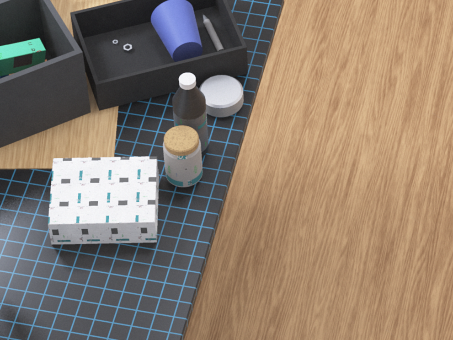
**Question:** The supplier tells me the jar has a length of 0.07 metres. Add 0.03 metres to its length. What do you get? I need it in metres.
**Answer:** 0.1 metres

